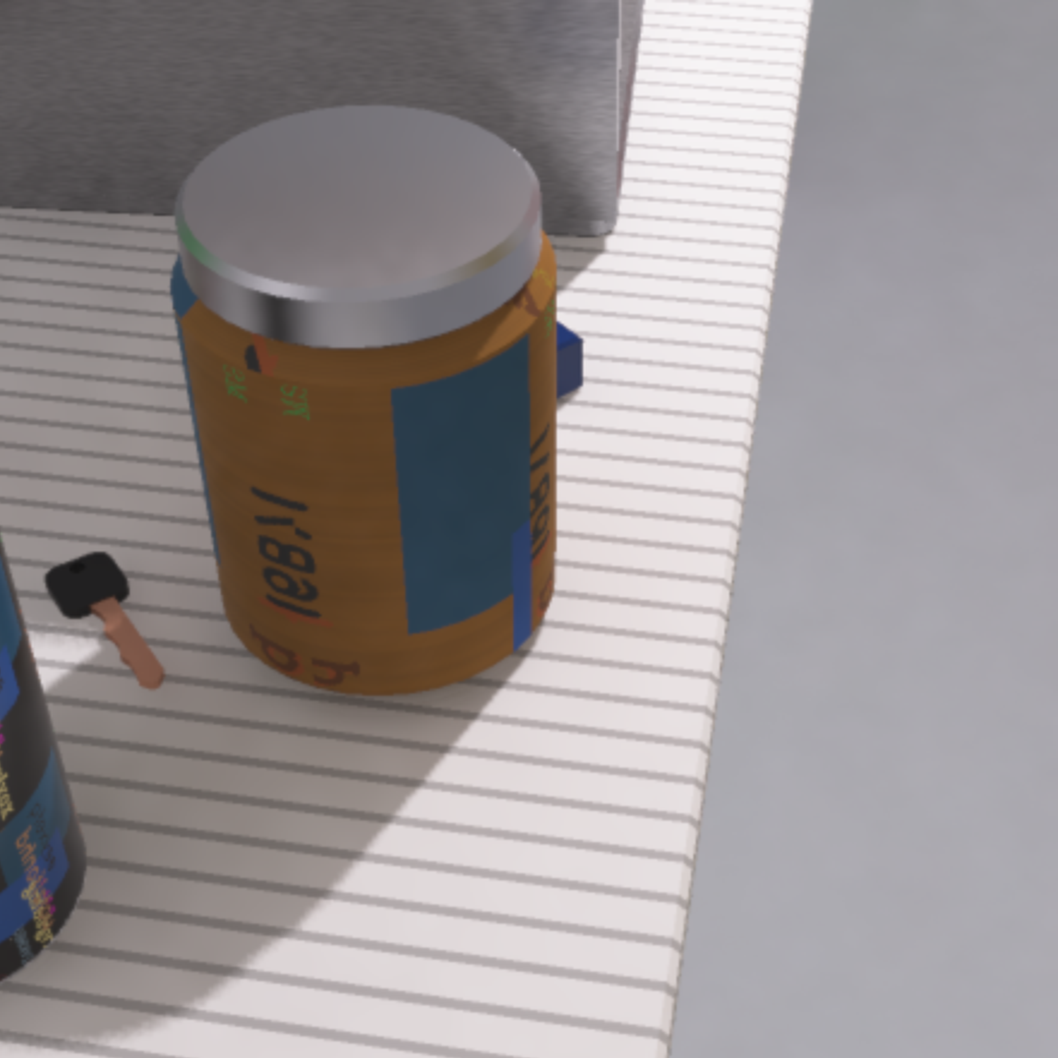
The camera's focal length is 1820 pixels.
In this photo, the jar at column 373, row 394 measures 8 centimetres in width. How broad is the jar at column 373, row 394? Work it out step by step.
Real size ≈ 8.0 cm, as given
No estimate is needed, so the answer is 8.0 cm.
